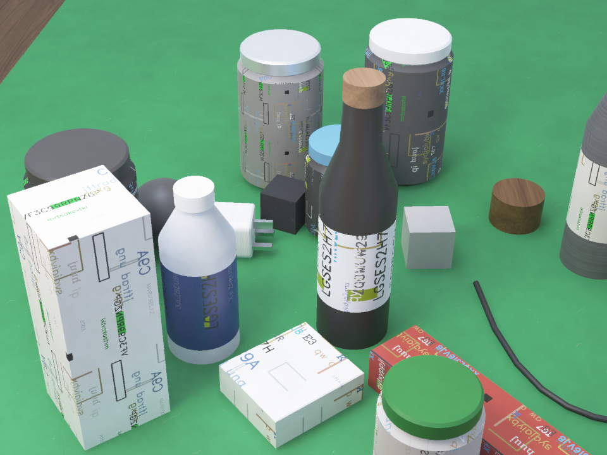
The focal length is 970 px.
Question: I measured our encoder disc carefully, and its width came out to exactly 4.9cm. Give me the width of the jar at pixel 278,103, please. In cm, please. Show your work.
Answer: Depth ~ 93.8 cm
Edges: (238, 109), (322, 109)
Size in pixels = 322 - 238 = 84 px
Physical size = depth * size in pixels / focal length = 93.8 * 84 / 970 = 8.1 cm
